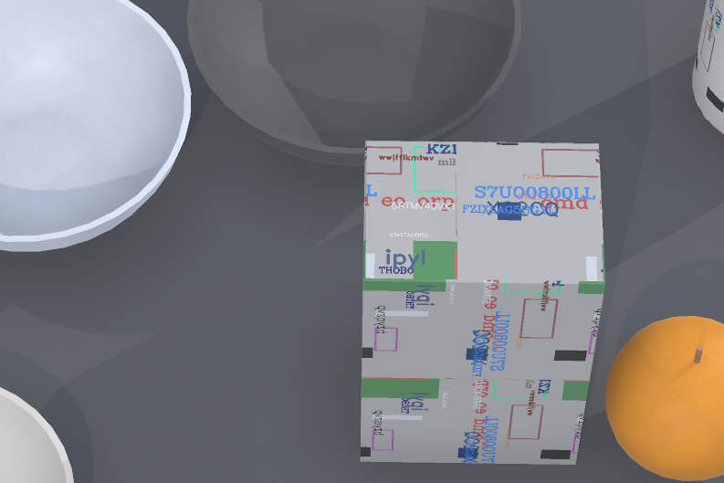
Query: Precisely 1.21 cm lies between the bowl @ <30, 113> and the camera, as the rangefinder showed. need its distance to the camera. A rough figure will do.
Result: That 1.21 cm doesn't fit this picture. I'd estimate 1.21 meters.
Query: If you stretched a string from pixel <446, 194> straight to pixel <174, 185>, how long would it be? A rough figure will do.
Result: 0.21 meters
